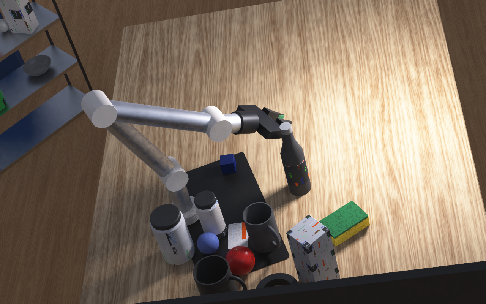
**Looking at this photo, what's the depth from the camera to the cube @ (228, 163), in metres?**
2.66 m.

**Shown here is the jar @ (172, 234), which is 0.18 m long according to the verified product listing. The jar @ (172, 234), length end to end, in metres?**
0.18 m.

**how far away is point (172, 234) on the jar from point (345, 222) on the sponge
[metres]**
0.47 m.

